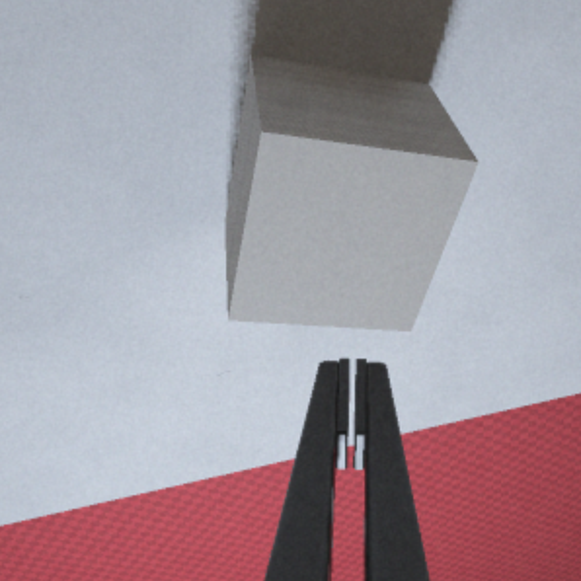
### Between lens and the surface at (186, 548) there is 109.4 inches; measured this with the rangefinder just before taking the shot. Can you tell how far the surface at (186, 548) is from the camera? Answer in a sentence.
The depth of the surface at (186, 548) is 109.4 inches.

